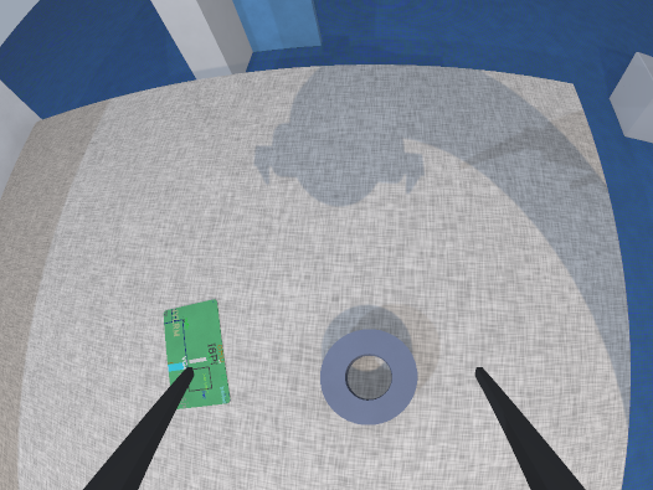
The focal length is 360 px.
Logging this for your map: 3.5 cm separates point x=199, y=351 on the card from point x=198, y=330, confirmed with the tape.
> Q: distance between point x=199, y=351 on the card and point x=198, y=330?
3.5 cm
